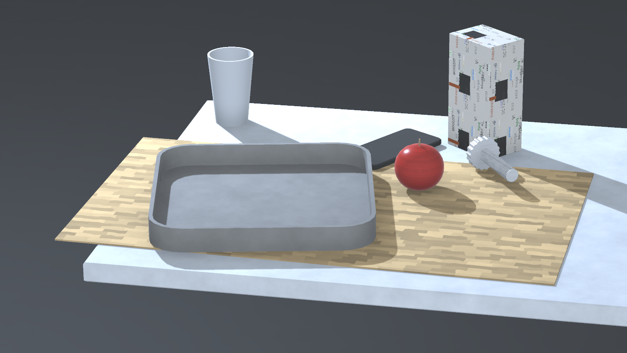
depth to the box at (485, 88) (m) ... 3.43
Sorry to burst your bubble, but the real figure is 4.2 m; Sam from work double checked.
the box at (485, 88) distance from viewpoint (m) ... 4.2
